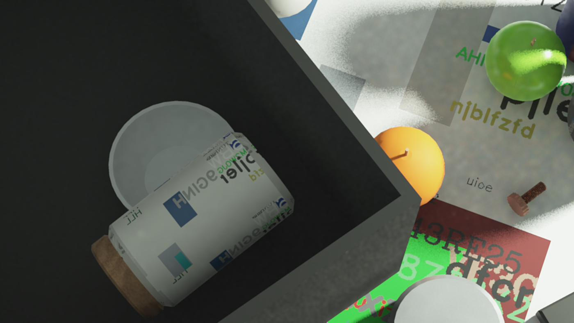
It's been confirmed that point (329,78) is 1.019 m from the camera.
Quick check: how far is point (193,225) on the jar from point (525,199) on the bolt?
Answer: 0.267 m.
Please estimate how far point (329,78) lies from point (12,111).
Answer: 0.252 m.
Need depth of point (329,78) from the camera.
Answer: 1.019 m.
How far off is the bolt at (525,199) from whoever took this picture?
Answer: 0.97 m.
